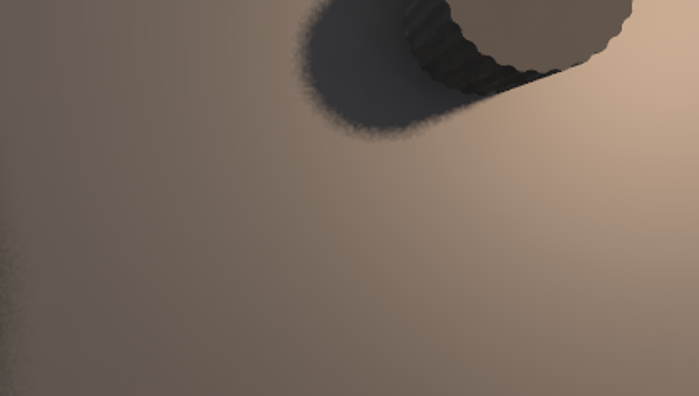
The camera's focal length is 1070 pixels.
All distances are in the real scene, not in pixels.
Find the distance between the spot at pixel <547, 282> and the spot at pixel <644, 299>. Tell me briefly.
That's roughly 0.5 inches.
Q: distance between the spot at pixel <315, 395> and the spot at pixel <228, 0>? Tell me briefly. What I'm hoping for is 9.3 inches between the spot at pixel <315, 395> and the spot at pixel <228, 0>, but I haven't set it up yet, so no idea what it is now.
About 1.9 inches.
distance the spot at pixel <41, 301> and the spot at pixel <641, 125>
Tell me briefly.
roughly 3 inches
